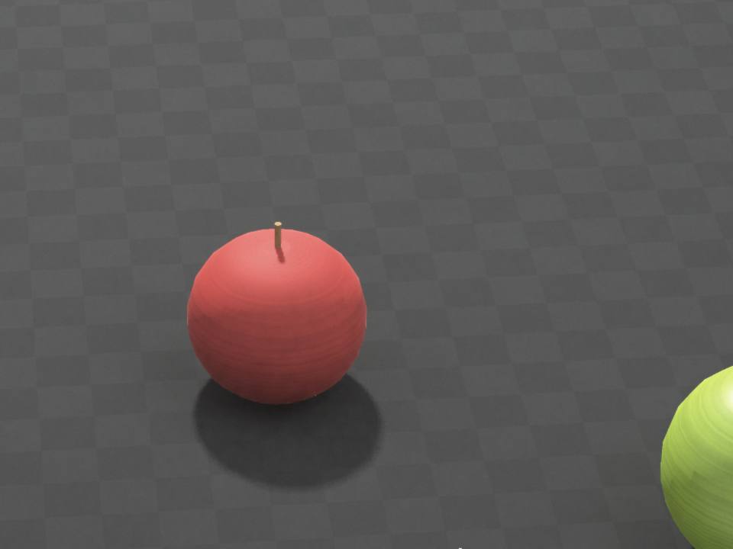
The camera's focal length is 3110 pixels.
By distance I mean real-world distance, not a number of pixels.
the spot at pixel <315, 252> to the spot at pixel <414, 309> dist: 9 centimetres.
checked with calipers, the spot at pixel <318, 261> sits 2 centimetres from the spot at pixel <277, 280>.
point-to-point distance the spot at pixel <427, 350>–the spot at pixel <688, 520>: 17 centimetres.
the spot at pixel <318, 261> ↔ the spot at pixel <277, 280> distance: 2 centimetres.
